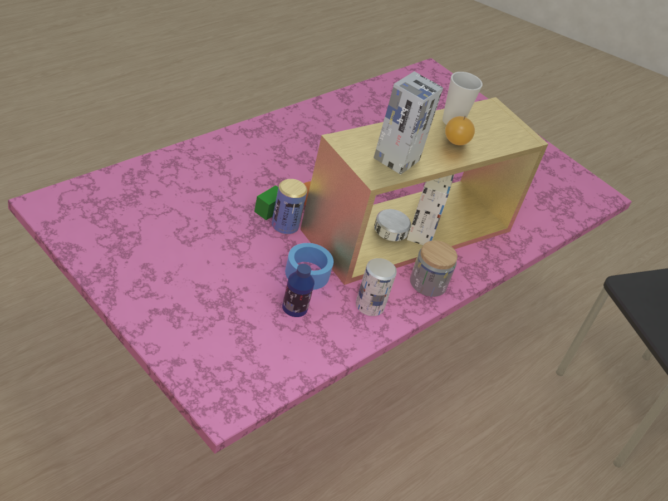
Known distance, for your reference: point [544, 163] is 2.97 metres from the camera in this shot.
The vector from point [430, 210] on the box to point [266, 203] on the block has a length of 0.45 metres.
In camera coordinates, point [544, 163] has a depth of 2.97 metres.
